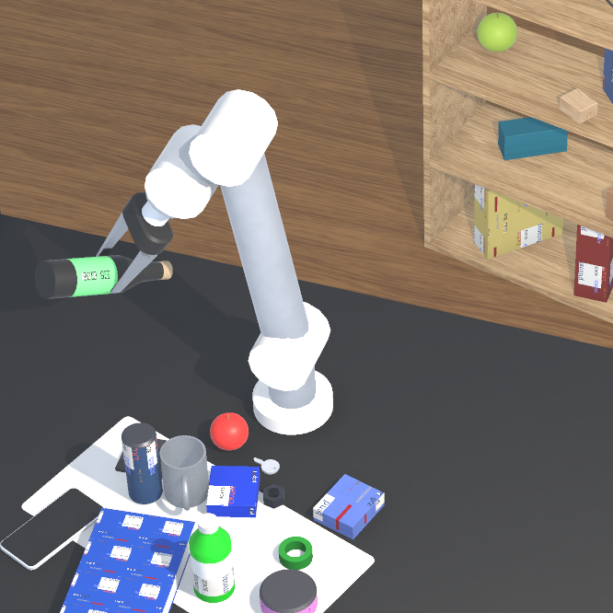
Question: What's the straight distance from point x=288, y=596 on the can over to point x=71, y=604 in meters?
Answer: 0.32

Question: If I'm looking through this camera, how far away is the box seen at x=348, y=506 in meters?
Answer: 3.76

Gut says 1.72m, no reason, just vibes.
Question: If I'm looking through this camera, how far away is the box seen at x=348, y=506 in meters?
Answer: 3.76

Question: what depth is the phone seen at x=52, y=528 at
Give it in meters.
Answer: 3.78

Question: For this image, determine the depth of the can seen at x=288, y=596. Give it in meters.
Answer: 3.63

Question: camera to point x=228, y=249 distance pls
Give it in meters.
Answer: 5.24

